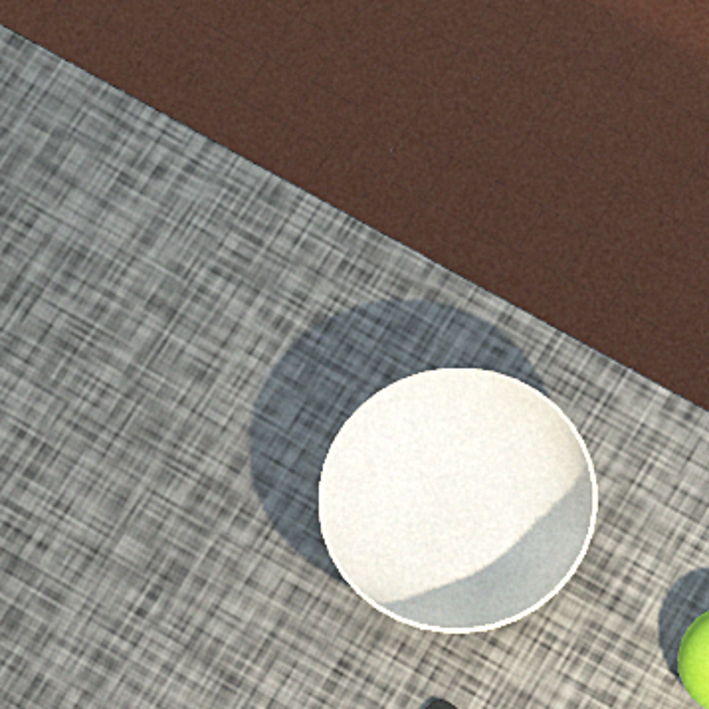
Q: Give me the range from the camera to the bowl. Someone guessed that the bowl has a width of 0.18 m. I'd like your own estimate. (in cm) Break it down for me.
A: True span ≈ 19.5 cm
Edge pixels: (319, 501), (595, 501)
Span in pixels = 595 − 319 = 276 px
Focal length ≈ 3340 px
Distance = focal length × true span ÷ span in pixels = 3340 × 19.5 ÷ 276 = 236.0 cm
